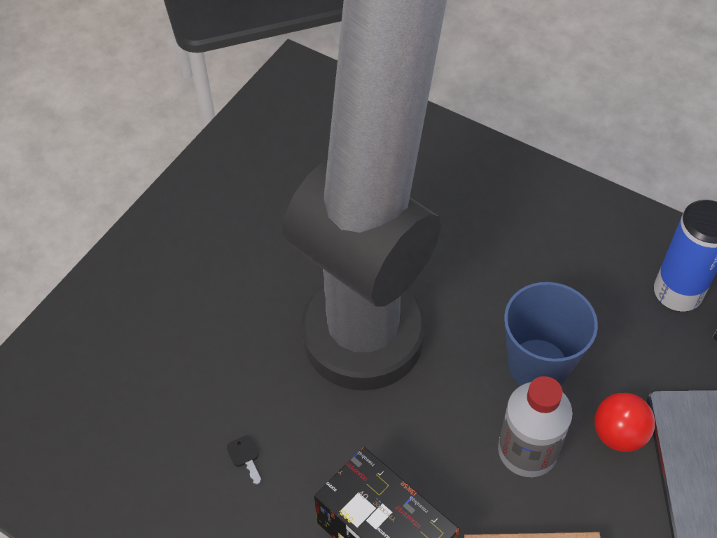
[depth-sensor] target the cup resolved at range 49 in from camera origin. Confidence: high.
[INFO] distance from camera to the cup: 49 in
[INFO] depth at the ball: 45 in
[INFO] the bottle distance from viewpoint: 42 in
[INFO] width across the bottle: 3 in
